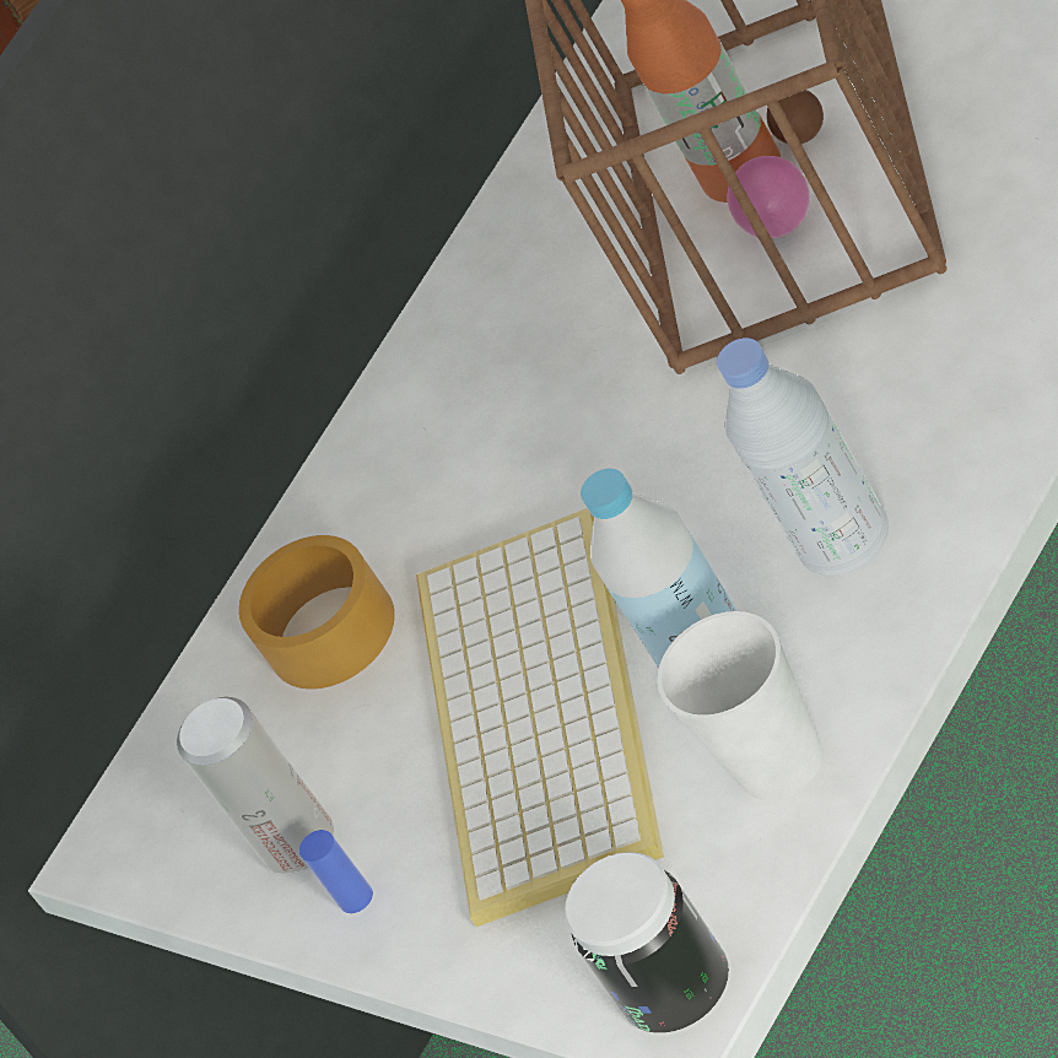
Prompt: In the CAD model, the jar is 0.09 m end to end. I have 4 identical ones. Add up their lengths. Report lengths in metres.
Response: 0.36

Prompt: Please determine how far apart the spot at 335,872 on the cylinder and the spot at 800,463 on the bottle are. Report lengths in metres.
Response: 0.3

